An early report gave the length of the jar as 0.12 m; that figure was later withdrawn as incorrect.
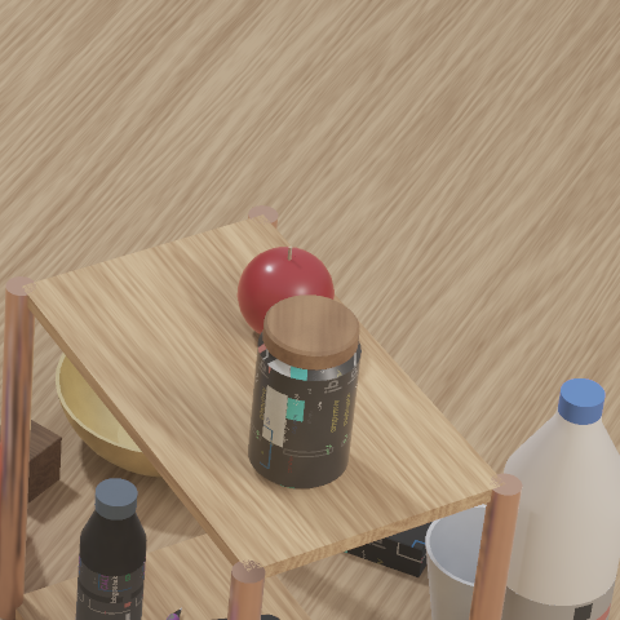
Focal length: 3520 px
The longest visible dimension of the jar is 0.13 m.
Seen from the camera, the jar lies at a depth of 2.22 m.
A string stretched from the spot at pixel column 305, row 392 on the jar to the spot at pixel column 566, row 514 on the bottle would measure 0.26 m.
